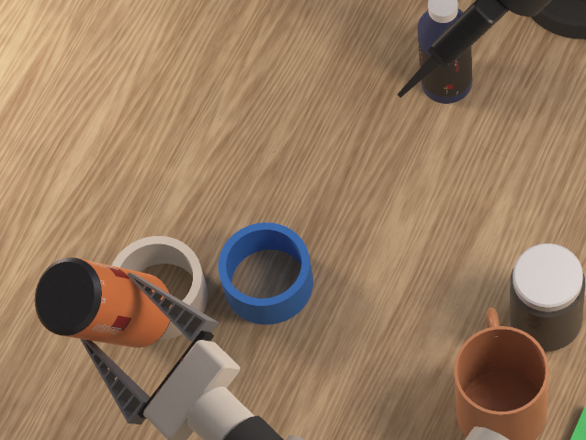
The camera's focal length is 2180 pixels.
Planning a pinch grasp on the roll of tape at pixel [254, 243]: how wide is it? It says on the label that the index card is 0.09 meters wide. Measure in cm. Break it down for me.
Distance: about 217.8 cm
Edge pixels: (222, 286), (309, 261)
Apparent span = sqrt((309 - 222)^2 + (286 - 261)^2) = 91 px
Physical span = distance * apparent span / focal length = 217.8 * 91 / 2180 = 9.1 cm
